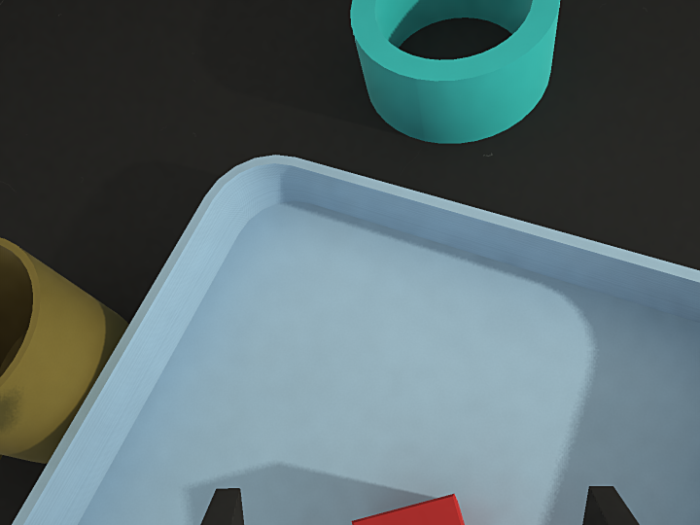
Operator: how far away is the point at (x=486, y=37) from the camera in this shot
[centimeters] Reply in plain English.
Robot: Depth: 35.2 cm.
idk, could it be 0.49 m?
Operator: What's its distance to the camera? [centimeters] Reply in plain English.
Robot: Depth: 35.2 cm.
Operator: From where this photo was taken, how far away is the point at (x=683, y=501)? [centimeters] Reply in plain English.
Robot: Roughly 23.4 cm from the viewpoint.
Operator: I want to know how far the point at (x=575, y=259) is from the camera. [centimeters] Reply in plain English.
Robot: The camera is 25.7 cm from the point at (x=575, y=259).
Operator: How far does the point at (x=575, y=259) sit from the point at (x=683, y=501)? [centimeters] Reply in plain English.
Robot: Approximately 9.9 cm.
